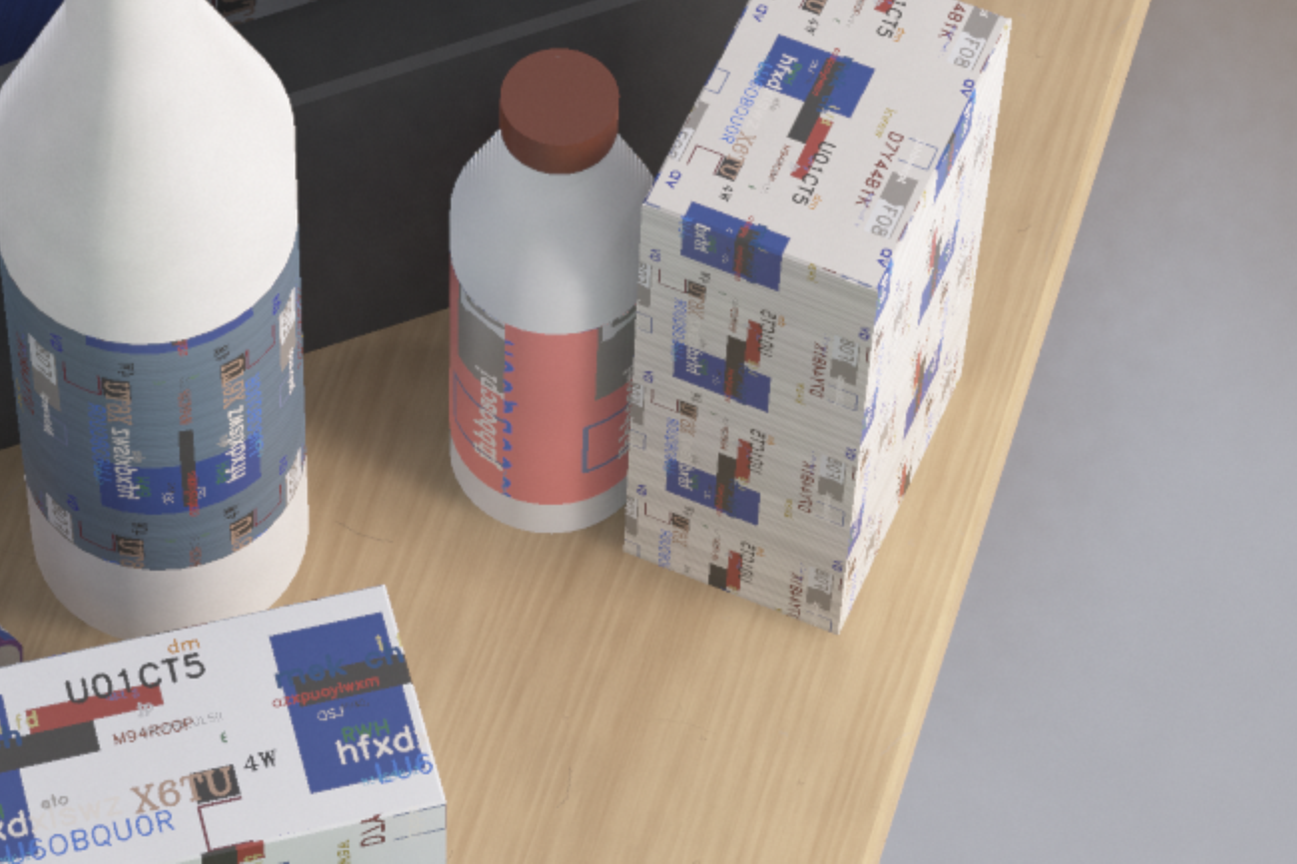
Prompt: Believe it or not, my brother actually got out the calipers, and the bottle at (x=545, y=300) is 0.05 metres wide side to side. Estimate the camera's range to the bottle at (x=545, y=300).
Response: 1.44 metres.

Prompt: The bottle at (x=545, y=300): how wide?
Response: 0.05 metres.

